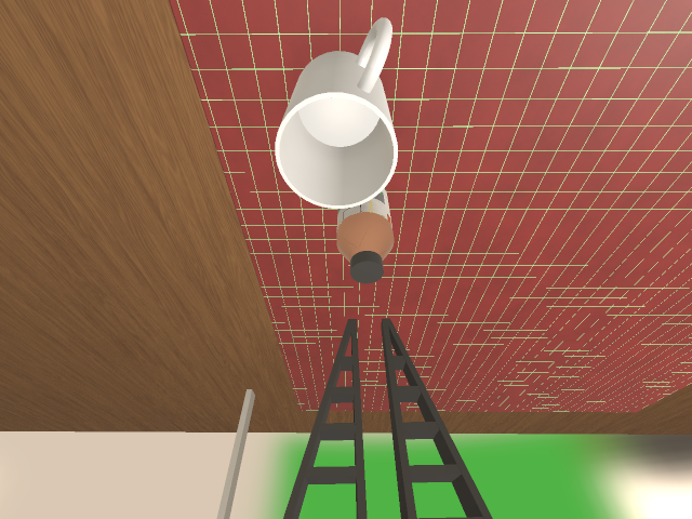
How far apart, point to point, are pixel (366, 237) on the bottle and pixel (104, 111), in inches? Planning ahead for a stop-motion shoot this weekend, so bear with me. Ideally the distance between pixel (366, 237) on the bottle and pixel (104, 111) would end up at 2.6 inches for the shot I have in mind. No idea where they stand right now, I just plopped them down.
About 52.1 inches.
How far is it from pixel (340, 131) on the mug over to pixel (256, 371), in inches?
About 105 inches.
